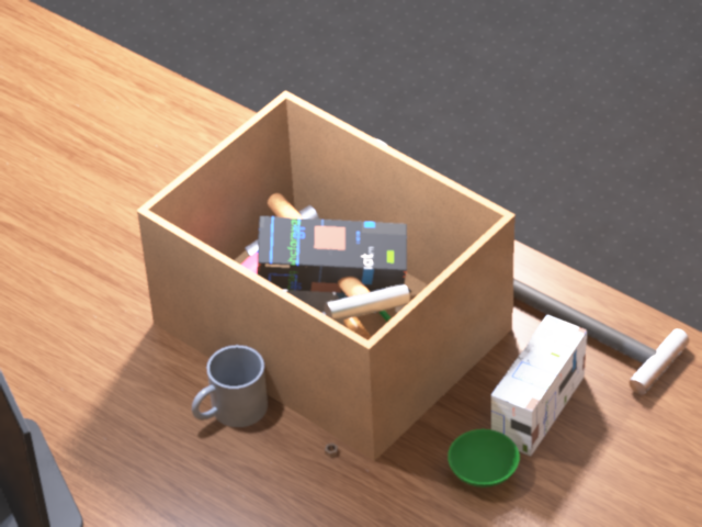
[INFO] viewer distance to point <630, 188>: 4.69 m
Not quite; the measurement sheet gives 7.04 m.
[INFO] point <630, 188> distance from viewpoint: 7.04 m
